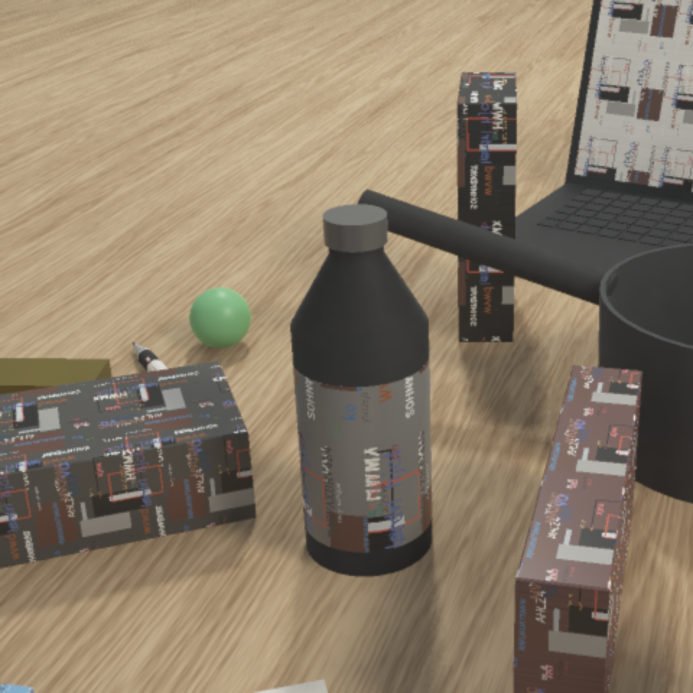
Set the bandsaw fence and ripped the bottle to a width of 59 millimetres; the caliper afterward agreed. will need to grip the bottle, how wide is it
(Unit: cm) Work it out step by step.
Actual span = 5.9 cm (from the question)
There's nothing to calculate: the width is 5.9 cm.
